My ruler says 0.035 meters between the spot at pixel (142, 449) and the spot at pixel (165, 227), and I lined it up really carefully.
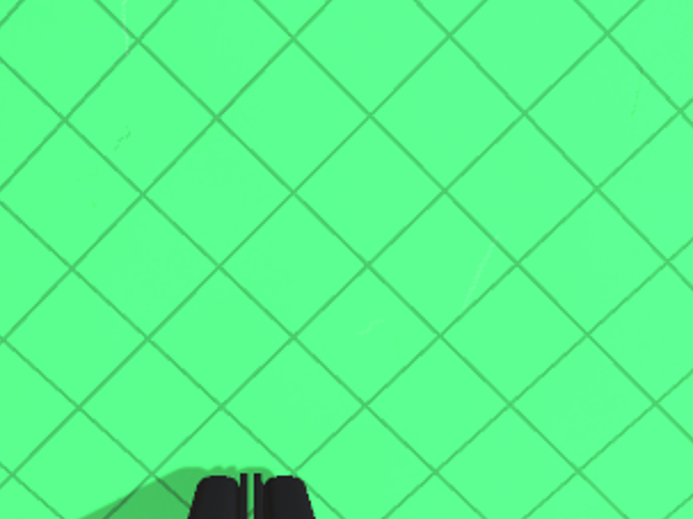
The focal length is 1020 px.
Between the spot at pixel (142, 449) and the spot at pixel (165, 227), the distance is 0.035 meters.
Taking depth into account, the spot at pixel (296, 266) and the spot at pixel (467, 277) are 0.025 meters apart.
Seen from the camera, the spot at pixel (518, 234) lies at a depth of 0.153 meters.
